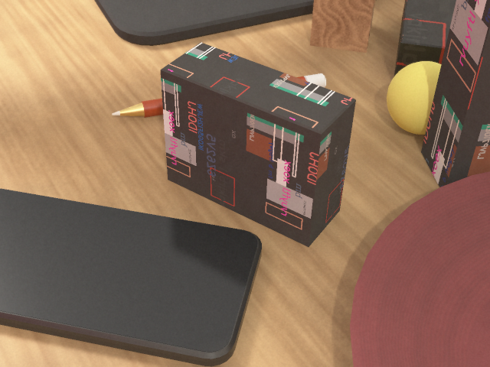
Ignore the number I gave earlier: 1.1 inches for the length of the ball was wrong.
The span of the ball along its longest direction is 1.4 inches.
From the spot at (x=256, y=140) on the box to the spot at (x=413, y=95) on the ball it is 4.2 inches.
